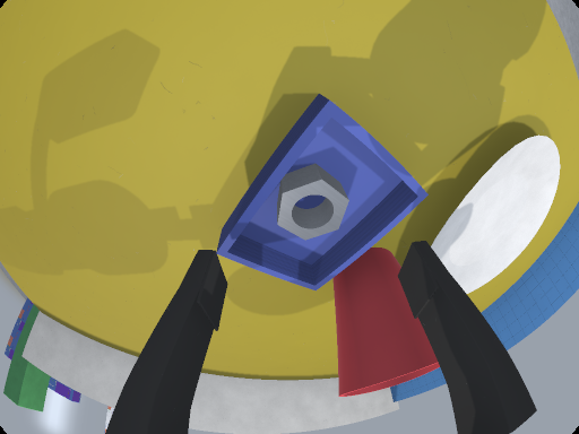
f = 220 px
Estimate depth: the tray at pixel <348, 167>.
11.1 cm
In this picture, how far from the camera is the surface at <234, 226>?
10.7 cm
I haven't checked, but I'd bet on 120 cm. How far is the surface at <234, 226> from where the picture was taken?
10.7 cm
